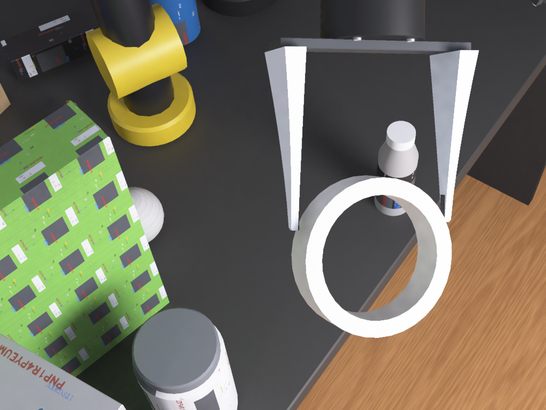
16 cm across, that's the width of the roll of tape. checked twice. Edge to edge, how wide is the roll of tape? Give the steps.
Real size ≈ 16.0 cm (your figure)
There's nothing to calculate: the width is 16.0 cm.
